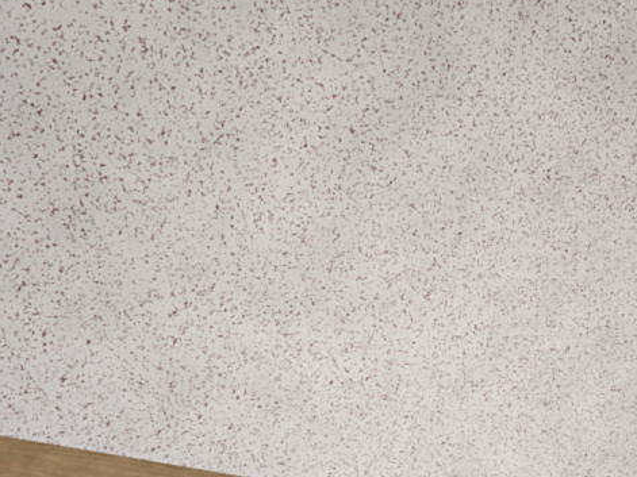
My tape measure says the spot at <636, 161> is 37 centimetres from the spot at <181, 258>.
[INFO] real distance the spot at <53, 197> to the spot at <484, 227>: 31 centimetres
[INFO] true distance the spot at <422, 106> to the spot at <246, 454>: 30 centimetres
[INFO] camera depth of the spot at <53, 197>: 28 centimetres
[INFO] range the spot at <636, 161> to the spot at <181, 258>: 37 centimetres
